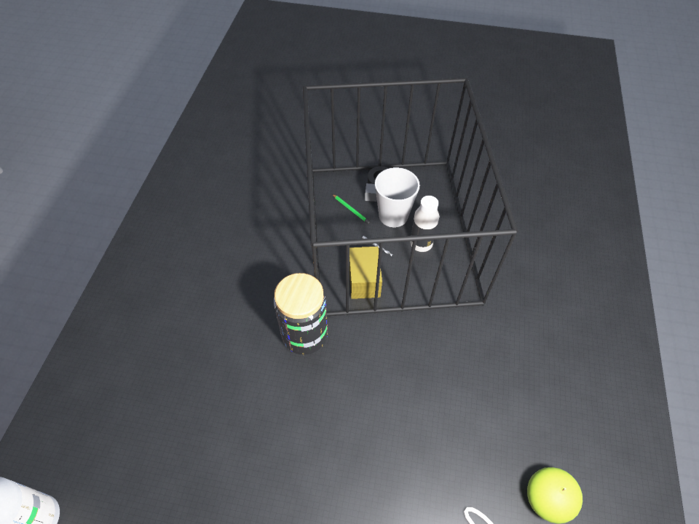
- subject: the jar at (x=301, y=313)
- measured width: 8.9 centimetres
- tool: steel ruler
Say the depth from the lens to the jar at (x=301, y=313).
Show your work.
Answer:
Actual span ≈ 8.9 cm (from the question)
Edges: (277, 315), (326, 312)
Apparent span = √((326 - 277)² + (315 - 312)²) = 49 px
Focal length ≈ 520 px
Depth = focal length · actual span / apparent span = 520 · 8.9 / 49 = 94.4 cm
